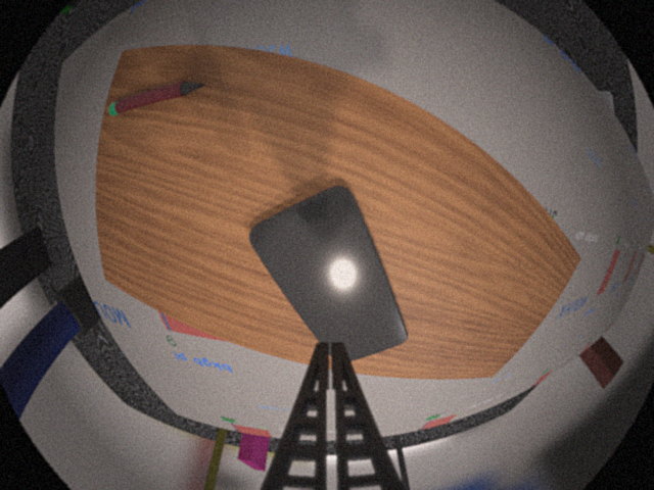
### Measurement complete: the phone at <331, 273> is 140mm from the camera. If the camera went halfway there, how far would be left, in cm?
Going by the figure you gave, it's 7 centimeters.

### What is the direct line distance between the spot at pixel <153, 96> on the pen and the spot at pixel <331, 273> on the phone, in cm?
I get 16.9 centimeters.

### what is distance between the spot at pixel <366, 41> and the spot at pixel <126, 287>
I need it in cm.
29 centimeters

